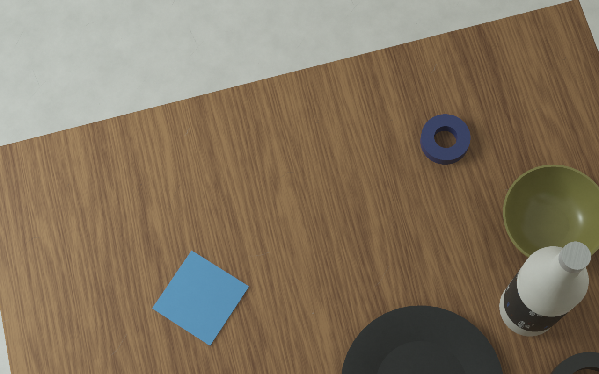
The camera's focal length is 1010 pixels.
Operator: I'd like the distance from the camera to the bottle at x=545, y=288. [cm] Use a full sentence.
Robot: The z-distance from the camera to the bottle at x=545, y=288 is 112.3 cm.
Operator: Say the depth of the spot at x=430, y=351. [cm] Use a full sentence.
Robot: The camera is separated from the spot at x=430, y=351 by 132 cm.
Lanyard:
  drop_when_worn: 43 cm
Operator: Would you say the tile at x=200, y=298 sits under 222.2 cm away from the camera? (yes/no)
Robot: yes
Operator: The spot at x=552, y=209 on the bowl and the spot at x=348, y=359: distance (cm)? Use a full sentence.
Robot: The Euclidean distance from the spot at x=552, y=209 on the bowl to the spot at x=348, y=359 measures 34.4 cm.
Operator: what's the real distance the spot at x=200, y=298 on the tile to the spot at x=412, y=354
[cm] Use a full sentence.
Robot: Measured in 3D, the distance from the spot at x=200, y=298 on the tile to the spot at x=412, y=354 is 29.1 cm.
